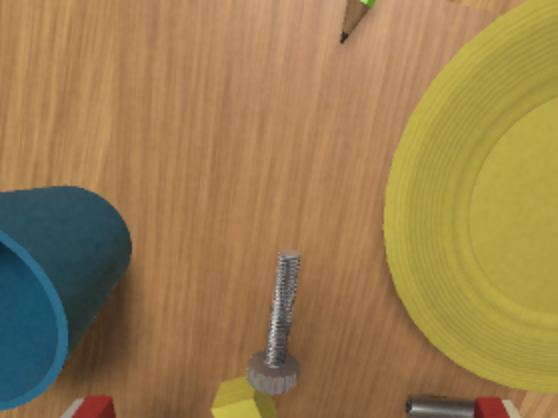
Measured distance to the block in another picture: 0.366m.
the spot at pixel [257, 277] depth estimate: 0.226m
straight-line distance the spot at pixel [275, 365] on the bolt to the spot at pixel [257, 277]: 0.041m
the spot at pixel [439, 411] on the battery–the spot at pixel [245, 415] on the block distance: 0.092m
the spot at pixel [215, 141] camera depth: 0.214m
